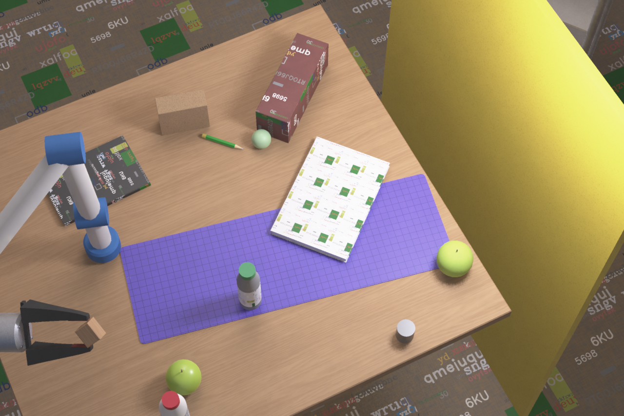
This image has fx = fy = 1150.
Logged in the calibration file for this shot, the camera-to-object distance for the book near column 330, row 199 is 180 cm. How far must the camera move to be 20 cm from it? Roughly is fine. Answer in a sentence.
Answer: That would be 160 cm.
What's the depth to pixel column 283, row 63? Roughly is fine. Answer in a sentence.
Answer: Measured from the camera, pixel column 283, row 63 is 186 cm away.
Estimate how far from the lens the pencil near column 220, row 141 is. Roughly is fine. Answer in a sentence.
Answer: The depth of the pencil near column 220, row 141 is 186 cm.
